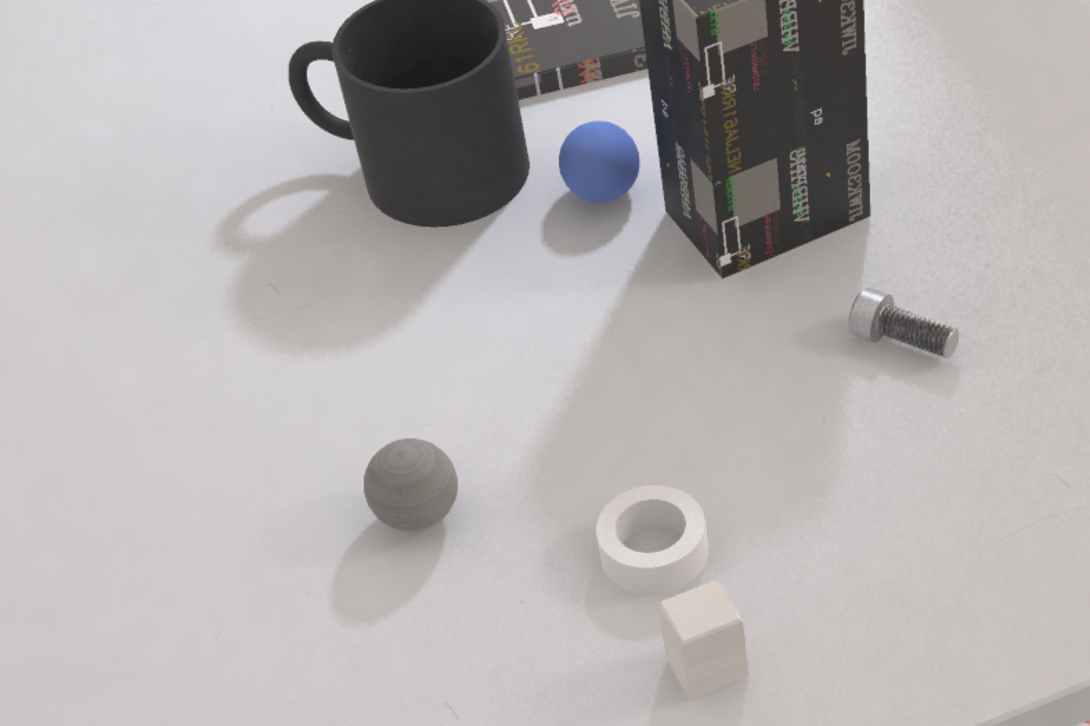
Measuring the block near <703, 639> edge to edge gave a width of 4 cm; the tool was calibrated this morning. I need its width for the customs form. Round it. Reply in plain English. The physical width of the block near <703, 639> comes out to 4 cm.
